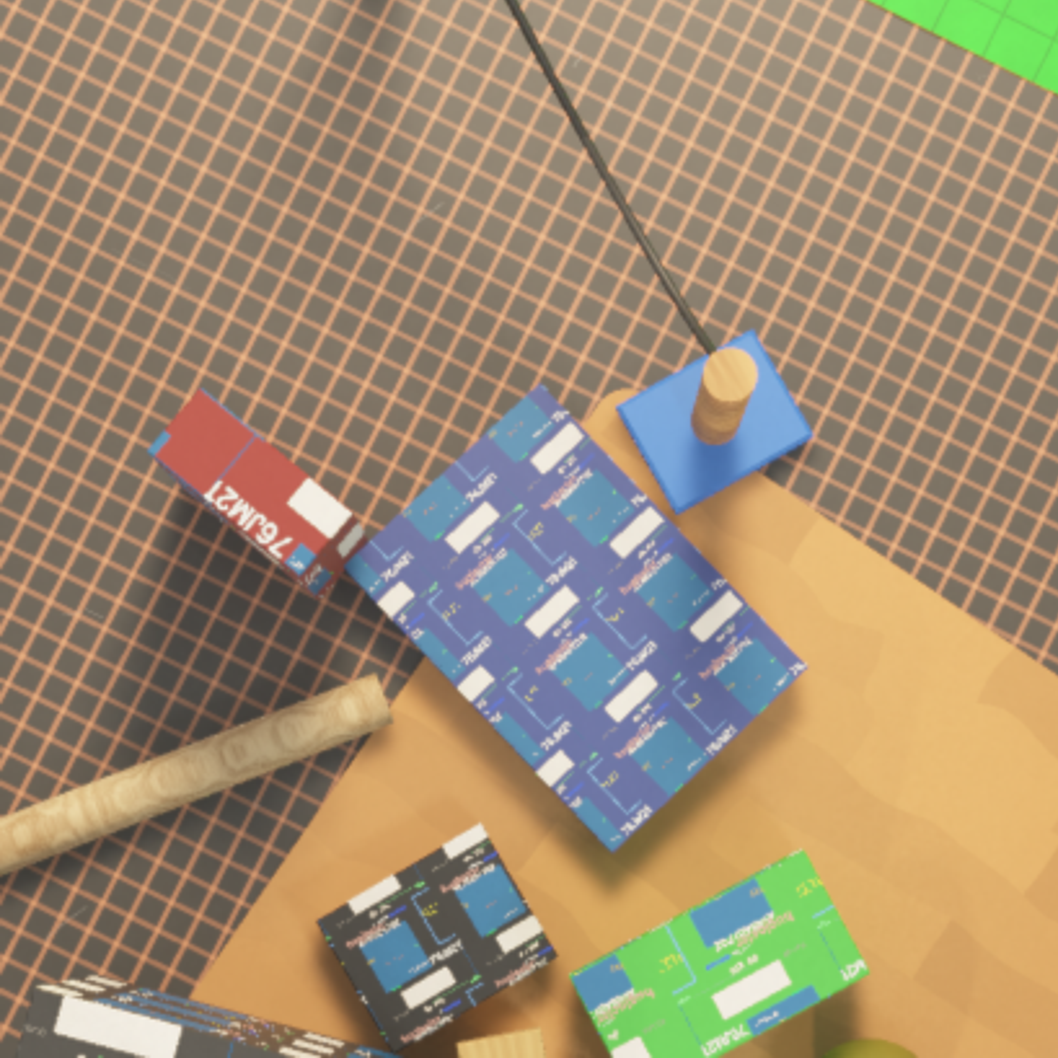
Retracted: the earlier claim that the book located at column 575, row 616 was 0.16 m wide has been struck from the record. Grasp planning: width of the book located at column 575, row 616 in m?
0.12 m
